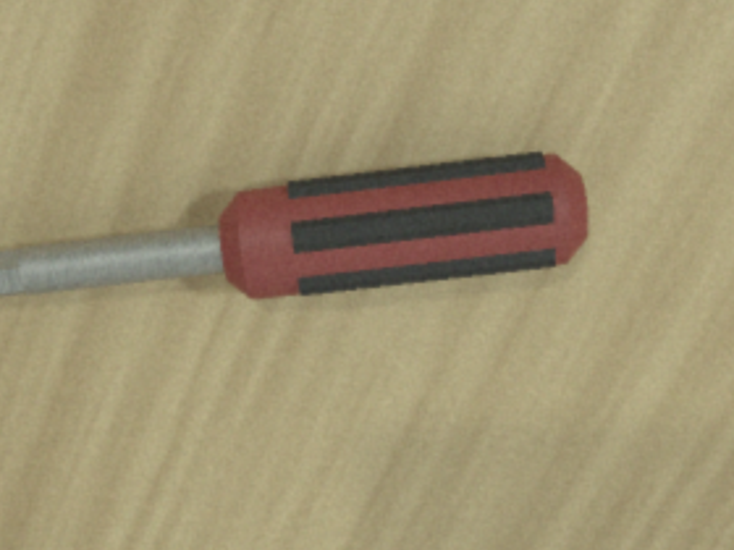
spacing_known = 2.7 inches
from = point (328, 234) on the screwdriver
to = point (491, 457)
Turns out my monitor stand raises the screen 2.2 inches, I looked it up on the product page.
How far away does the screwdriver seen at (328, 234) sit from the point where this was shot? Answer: 8.9 inches
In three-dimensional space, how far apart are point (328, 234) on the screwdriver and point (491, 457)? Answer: 2.7 inches
